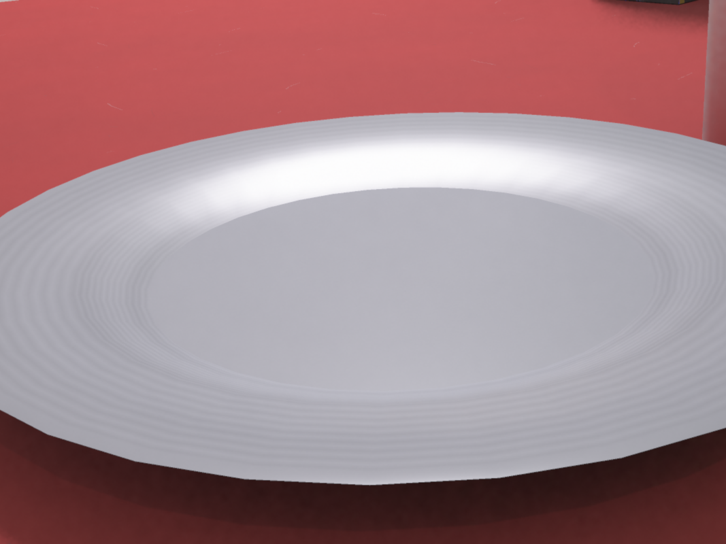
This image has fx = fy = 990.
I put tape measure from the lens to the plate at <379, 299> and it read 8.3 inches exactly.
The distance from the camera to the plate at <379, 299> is 8.3 inches.
